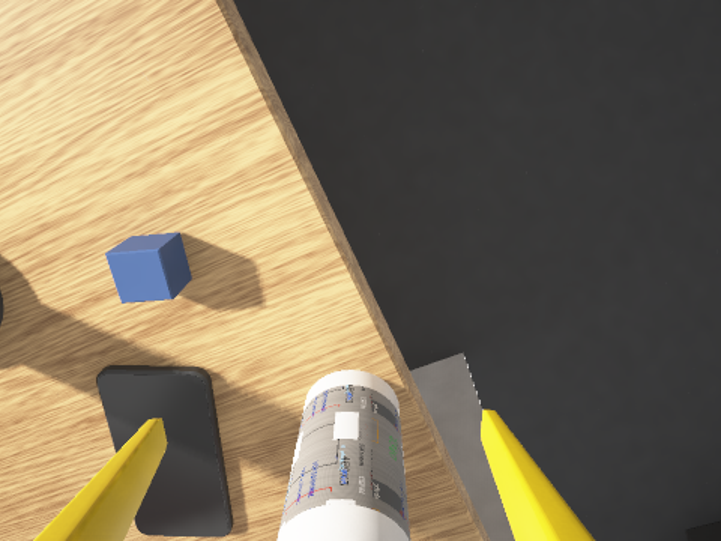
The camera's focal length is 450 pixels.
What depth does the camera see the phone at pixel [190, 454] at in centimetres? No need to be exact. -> 30
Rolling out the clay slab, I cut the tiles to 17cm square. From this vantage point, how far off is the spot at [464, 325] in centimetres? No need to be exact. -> 110
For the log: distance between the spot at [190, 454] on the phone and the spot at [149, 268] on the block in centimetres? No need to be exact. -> 14
